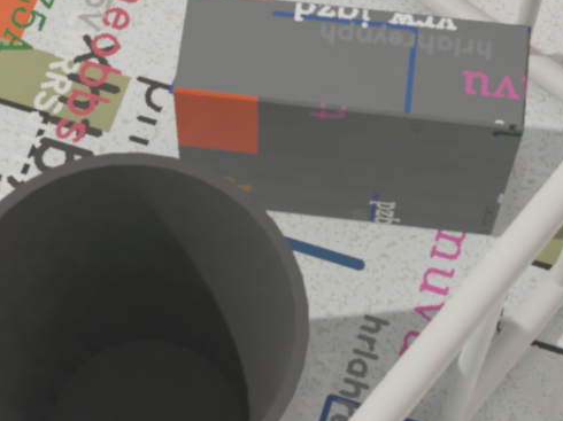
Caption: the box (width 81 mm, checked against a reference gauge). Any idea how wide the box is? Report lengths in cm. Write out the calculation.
True size ≈ 8.1 cm (your figure)
No estimate is needed, so the answer is 8.1 cm.
